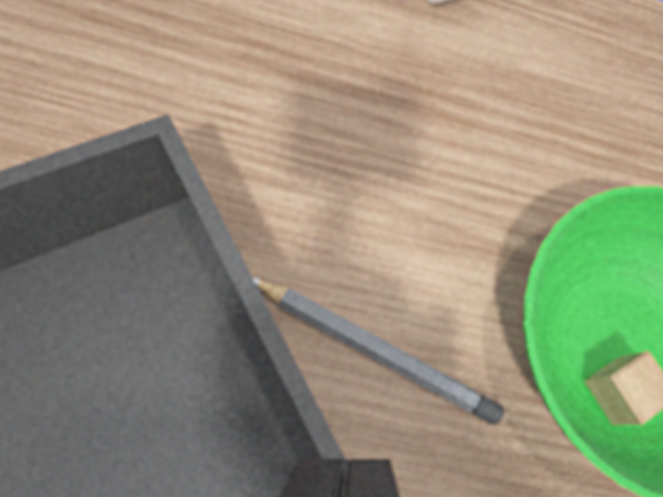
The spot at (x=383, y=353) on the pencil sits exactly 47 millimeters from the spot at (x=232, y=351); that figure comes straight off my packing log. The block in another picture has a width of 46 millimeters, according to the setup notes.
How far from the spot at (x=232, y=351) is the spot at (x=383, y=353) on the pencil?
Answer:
47 millimeters
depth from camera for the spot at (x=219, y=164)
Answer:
Roughly 175 millimeters
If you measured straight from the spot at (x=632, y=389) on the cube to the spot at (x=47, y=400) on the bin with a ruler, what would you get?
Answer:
Roughly 173 millimeters
